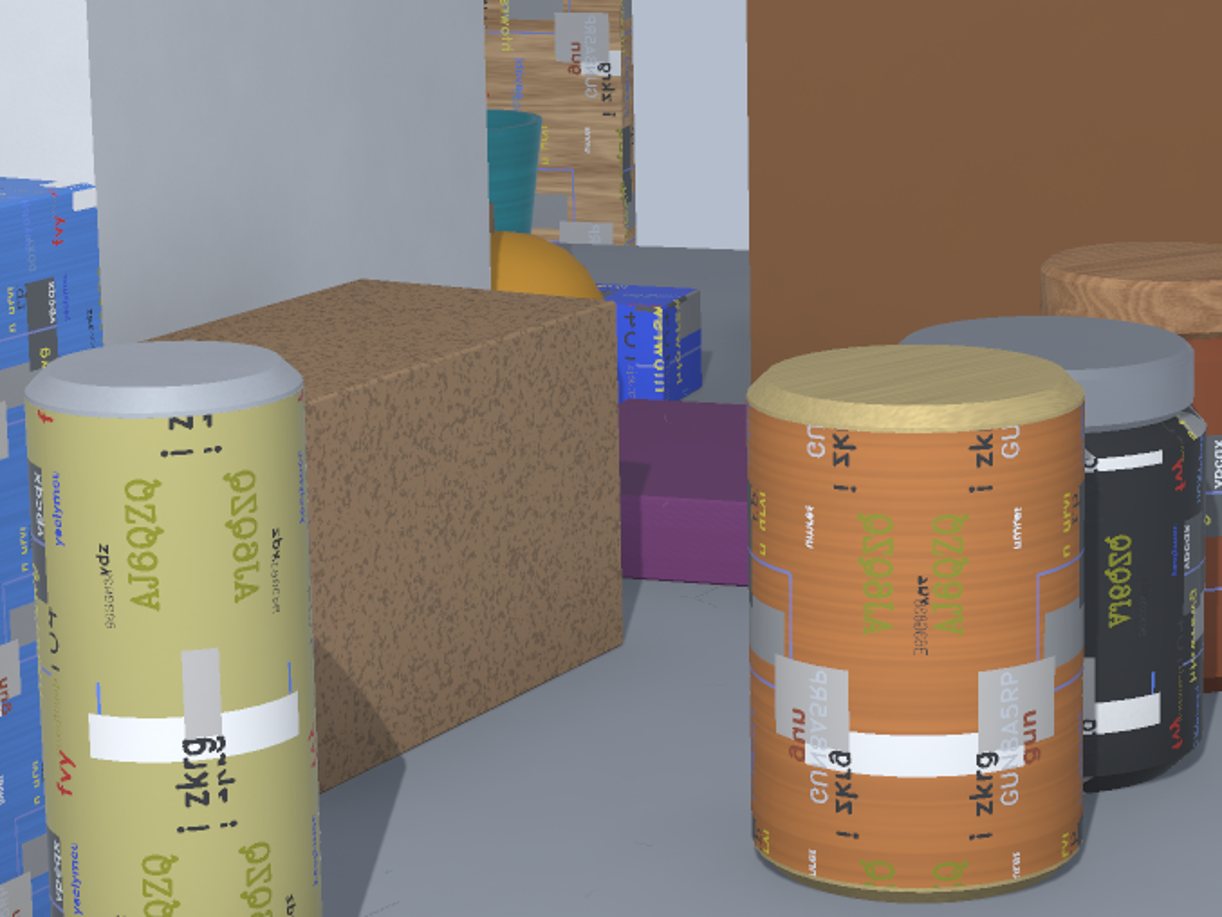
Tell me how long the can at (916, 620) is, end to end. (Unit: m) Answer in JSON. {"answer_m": 0.124}
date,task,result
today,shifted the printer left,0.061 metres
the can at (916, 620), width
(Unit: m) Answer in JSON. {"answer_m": 0.072}
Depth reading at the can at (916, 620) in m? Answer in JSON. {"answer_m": 0.753}
